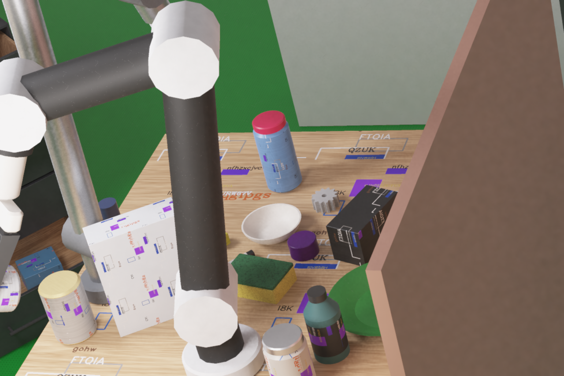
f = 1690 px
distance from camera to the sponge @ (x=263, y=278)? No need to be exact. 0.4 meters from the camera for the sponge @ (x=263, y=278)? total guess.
2.9 meters
